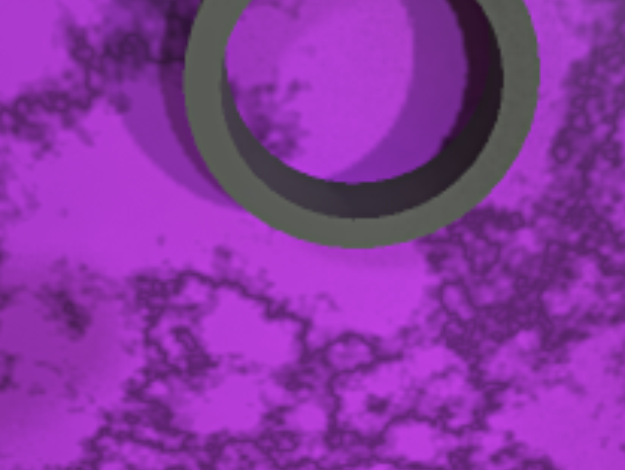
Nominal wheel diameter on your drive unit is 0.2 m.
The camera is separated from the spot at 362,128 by 0.314 m.
